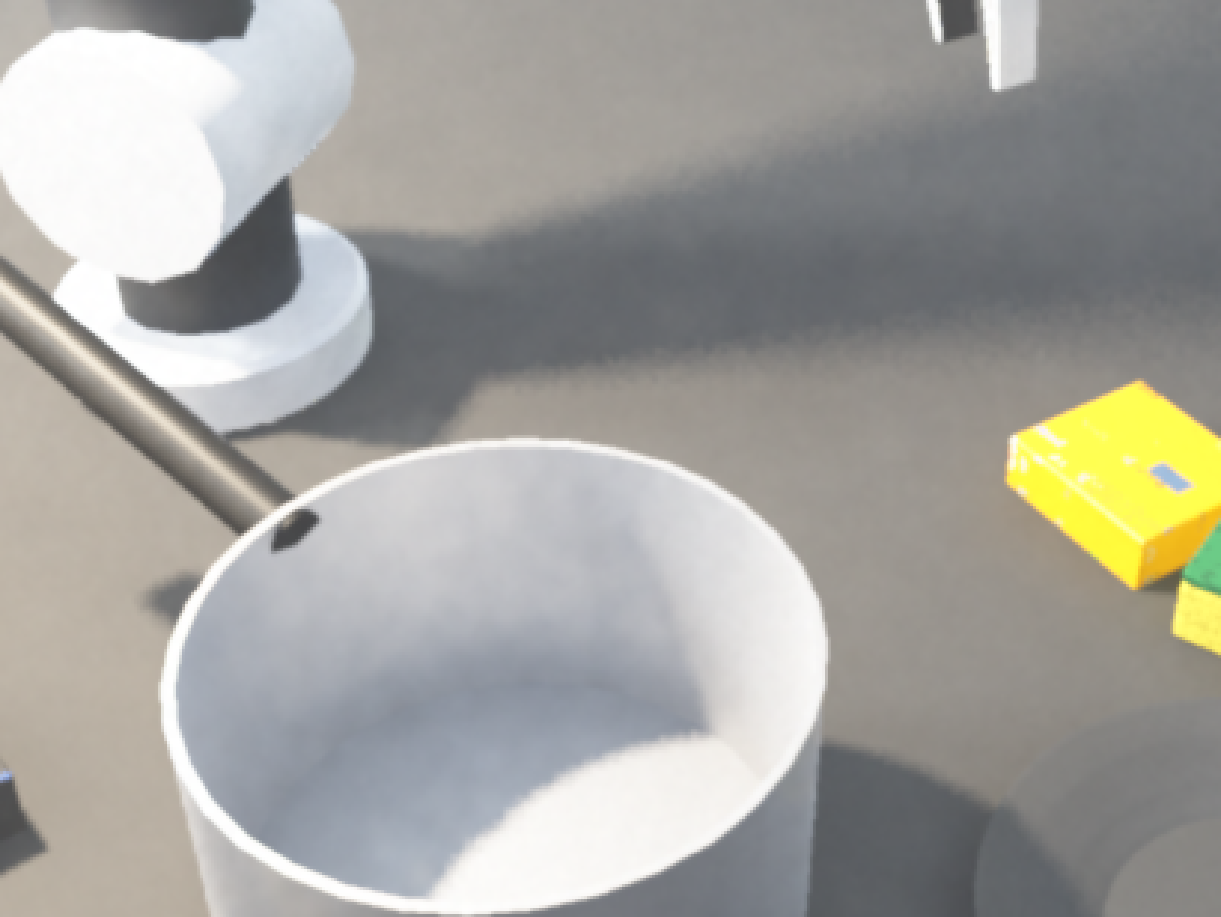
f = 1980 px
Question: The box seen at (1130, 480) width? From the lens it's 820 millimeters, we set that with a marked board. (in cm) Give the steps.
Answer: Depth: about 82.0 cm (your figure)
Edges: (1063, 416), (1204, 535)
Size in the image = sqrt((1204 - 1063)^2 + (535 - 416)^2) = 185 px
Real size = depth * size in the image / focal length = 82.0 * 185 / 1980 = 7.7 cm
